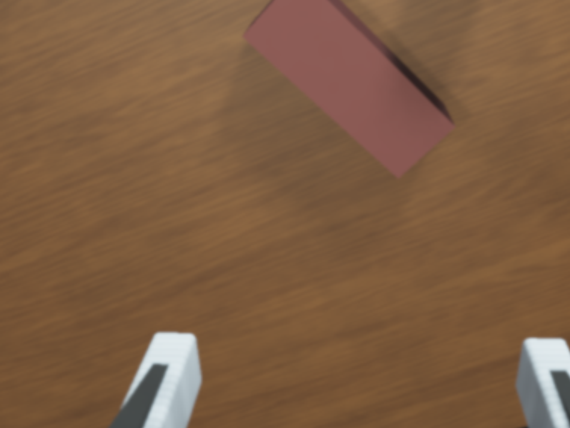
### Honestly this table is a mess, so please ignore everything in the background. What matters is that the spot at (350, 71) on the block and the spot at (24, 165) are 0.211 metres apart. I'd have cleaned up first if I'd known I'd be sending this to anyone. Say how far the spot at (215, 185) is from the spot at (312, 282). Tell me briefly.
0.093 metres

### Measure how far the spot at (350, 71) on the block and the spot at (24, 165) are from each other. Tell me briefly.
It's 0.211 metres.

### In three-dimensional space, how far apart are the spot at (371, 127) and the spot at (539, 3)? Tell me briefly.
0.114 metres

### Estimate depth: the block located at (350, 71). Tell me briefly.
The camera is 0.294 metres from the block located at (350, 71).

